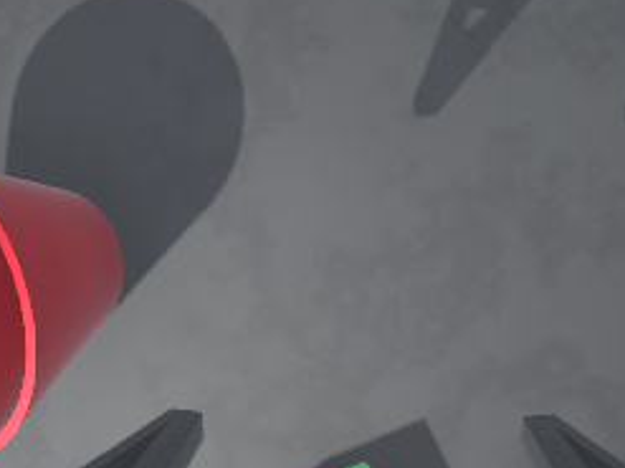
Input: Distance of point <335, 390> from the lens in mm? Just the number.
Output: 219
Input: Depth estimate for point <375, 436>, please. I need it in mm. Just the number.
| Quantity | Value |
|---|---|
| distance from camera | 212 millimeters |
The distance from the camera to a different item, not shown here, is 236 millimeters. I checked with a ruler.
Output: 212
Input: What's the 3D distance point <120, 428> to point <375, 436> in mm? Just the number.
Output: 107
